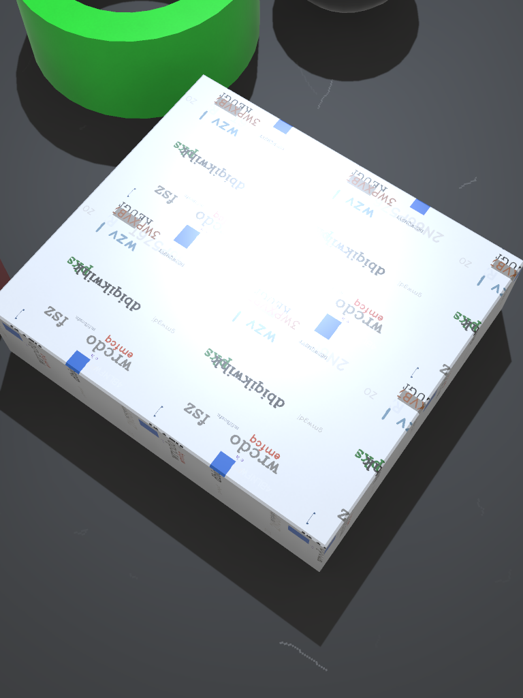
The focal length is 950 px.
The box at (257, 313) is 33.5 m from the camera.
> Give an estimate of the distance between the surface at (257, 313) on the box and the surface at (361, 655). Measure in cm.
12.3cm
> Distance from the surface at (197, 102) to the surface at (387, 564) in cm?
19cm
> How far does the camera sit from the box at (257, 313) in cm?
I think there's been a mix-up: it looks like 33.5cm, not 33.5 m.
